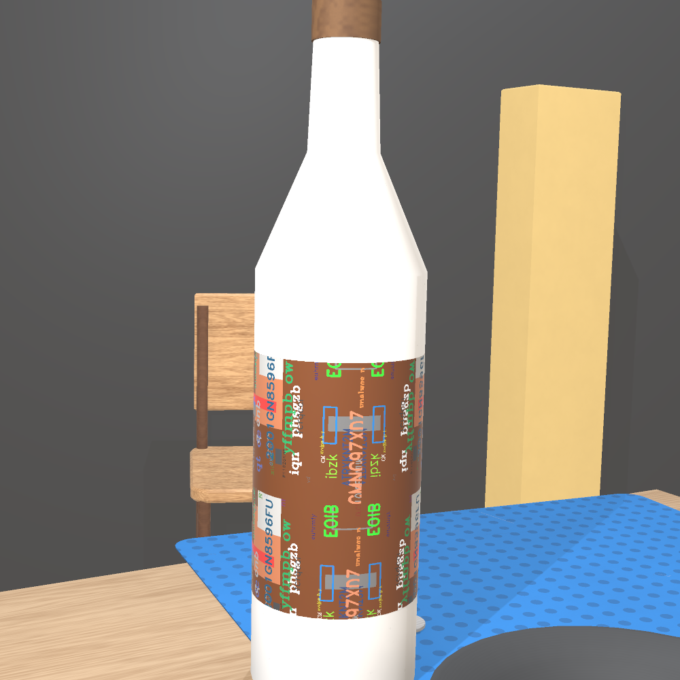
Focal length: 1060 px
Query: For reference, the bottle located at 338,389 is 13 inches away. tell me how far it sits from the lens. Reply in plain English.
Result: Measured from the camera, the bottle located at 338,389 is 13 inches away.
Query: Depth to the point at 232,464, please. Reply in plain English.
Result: Relative to the camera, the point at 232,464 sits at a depth of 75 inches.
